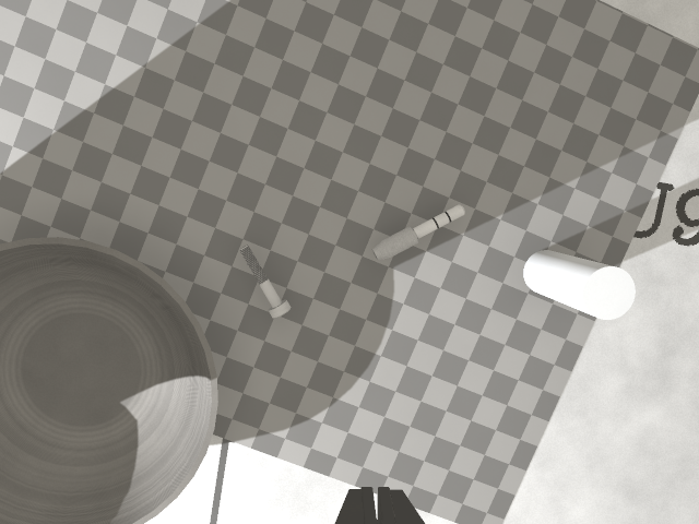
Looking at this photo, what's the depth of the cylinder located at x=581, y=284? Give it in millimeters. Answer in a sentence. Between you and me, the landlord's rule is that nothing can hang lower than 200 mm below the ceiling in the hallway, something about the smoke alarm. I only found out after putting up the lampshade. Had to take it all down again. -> The distance from the camera to the cylinder located at x=581, y=284 is 313 mm.
